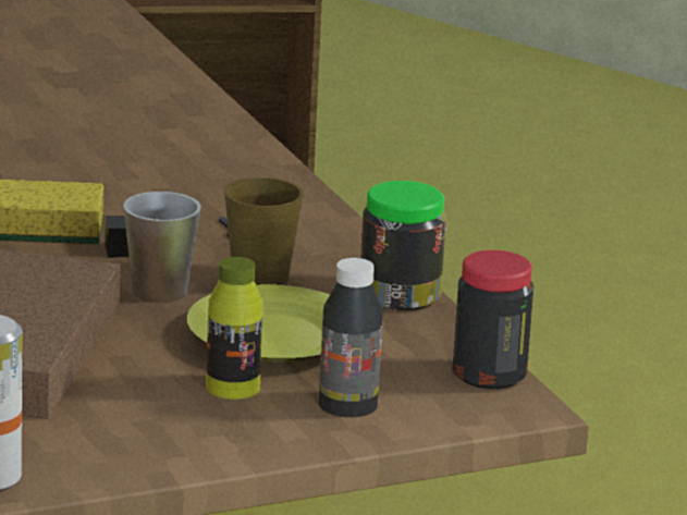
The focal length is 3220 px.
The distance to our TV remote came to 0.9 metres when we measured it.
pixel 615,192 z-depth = 5.4 metres.
